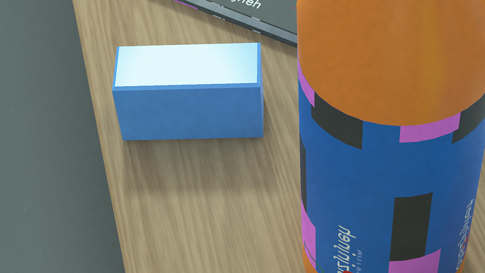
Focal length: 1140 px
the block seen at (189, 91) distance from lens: 0.483 m.
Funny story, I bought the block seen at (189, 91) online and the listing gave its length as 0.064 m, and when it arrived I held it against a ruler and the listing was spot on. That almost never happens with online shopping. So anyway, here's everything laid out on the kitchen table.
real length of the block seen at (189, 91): 0.064 m.
